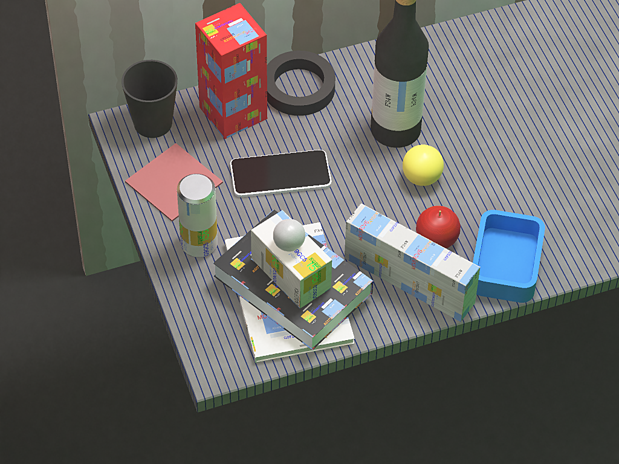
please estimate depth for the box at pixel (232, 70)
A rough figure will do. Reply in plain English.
Close to 2.8 m.
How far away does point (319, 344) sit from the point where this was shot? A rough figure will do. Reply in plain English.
The depth is 2.6 m.
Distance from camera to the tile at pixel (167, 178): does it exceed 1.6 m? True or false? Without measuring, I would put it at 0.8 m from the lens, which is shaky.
True
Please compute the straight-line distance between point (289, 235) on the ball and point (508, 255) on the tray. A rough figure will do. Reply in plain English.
0.4 m or so.
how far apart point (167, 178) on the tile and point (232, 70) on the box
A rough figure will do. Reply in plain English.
About 0.2 m.
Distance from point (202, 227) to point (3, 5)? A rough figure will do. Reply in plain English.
It's about 1.4 m.
